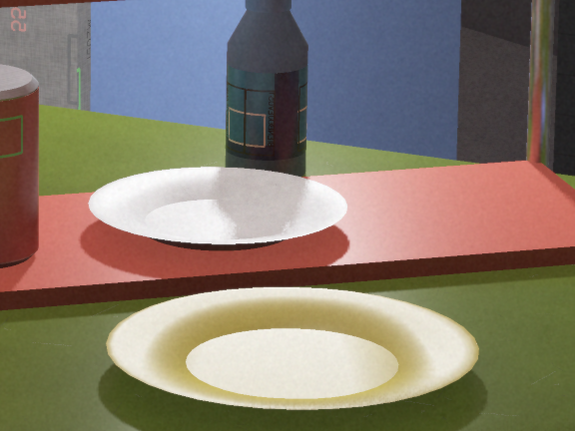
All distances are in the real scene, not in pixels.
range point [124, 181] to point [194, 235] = 0.09 m.
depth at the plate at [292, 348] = 2.45 m.
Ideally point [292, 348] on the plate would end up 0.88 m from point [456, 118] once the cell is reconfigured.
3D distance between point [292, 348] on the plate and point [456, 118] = 2.4 m.
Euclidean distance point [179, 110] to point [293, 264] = 1.78 m.
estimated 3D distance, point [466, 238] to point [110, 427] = 0.37 m.
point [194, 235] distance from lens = 2.61 m.
